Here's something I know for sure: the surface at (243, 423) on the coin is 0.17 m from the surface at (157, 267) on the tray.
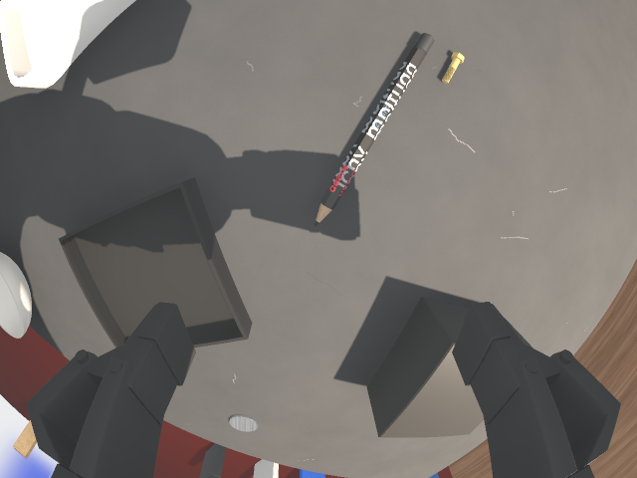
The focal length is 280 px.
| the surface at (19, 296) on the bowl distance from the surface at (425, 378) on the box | 0.324 m |
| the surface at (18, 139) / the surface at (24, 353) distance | 3.015 m |
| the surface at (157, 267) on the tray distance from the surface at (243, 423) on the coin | 0.17 m |
